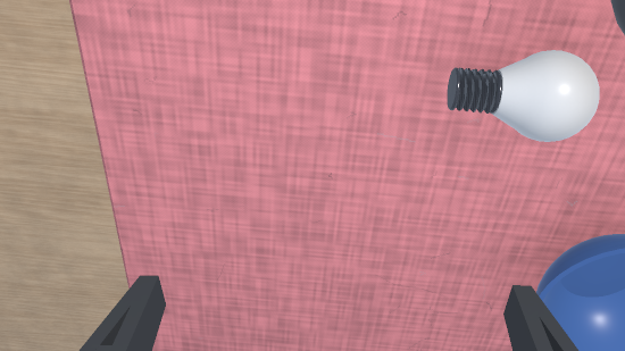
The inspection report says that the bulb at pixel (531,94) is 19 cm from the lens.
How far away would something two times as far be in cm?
38 cm
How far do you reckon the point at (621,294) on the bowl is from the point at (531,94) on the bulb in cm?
16 cm
